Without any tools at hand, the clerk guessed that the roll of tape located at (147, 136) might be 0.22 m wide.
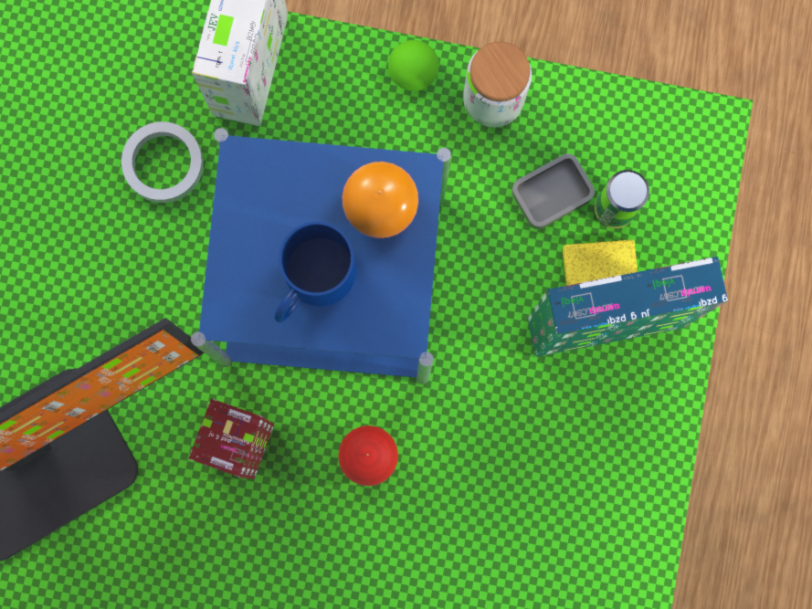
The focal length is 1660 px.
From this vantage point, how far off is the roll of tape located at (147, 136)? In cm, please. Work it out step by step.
Real size ≈ 10.7 cm
Edge pixels: (134, 133), (191, 190)
Size in pixels = √((191 - 134)² + (190 - 133)²) = 81 px
Depth = focal length × real size / size in pixels = 1660 × 10.7 / 81 = 219.3 cm
